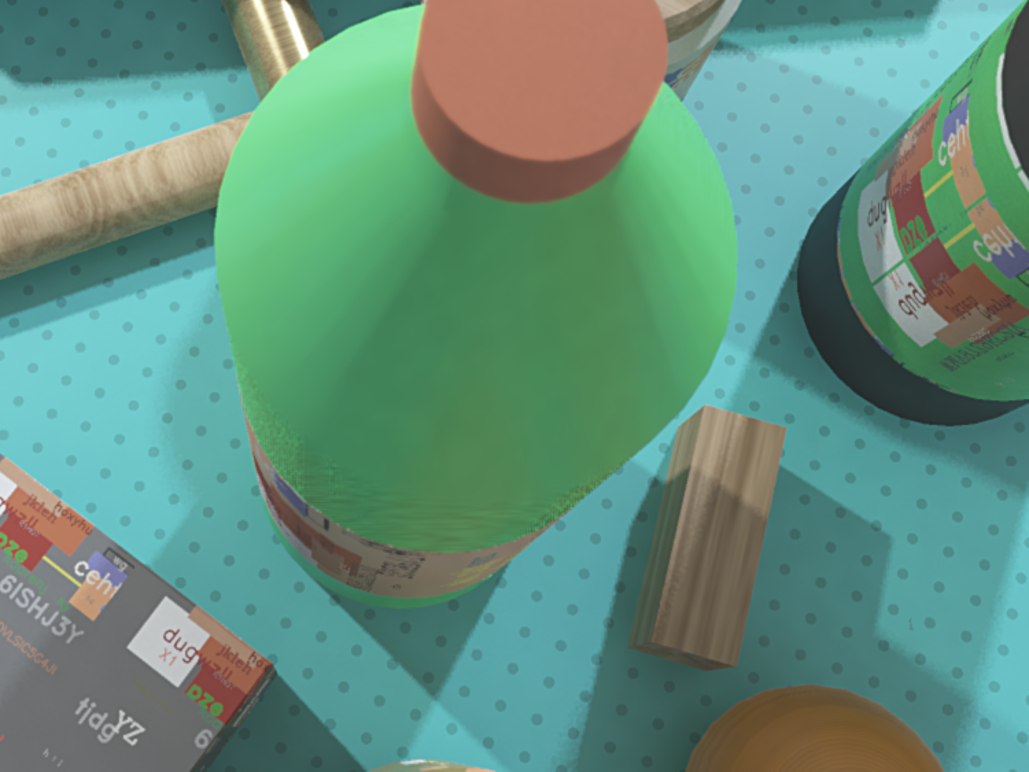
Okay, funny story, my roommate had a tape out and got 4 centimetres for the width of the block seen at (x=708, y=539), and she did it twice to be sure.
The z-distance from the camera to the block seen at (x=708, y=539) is 58 centimetres.
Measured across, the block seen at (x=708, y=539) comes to 4 centimetres.
